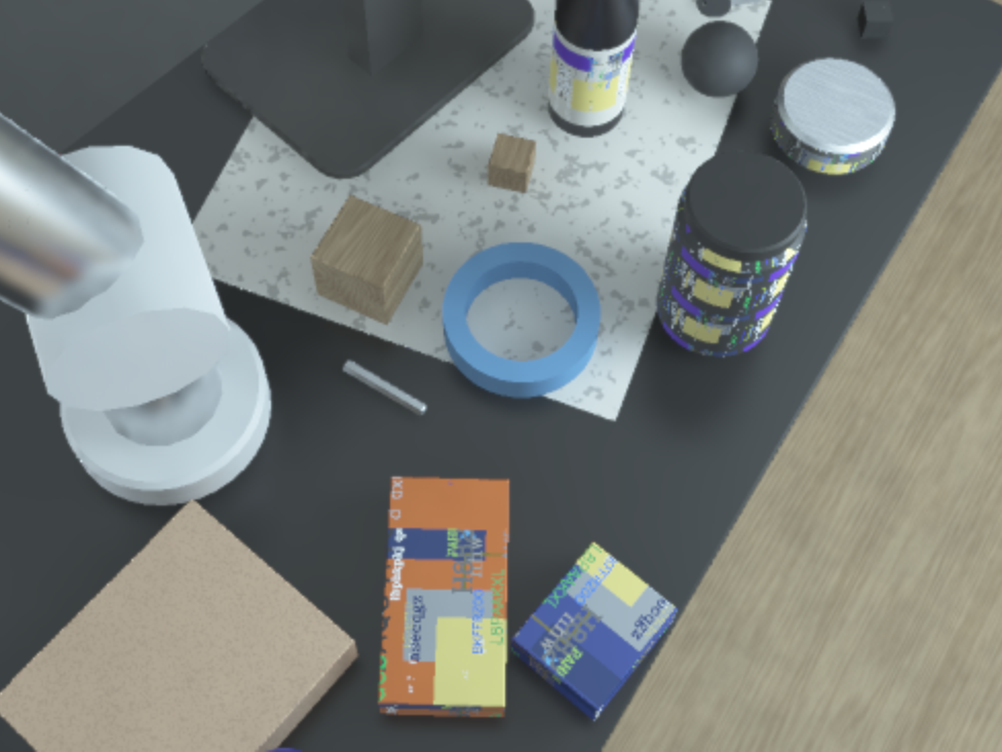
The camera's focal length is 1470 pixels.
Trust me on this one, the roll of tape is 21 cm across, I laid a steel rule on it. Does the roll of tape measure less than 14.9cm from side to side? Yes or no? No.
